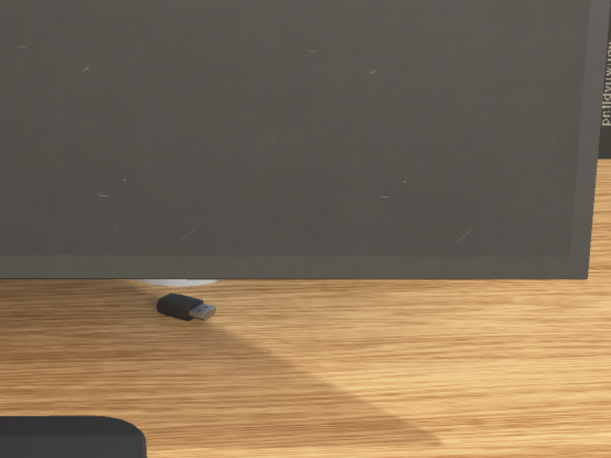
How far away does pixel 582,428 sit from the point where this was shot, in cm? about 113.1 cm
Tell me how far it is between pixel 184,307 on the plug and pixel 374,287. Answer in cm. about 12.5 cm
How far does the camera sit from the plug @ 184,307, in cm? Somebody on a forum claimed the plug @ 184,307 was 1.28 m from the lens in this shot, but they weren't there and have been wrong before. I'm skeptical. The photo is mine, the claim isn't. about 124.5 cm
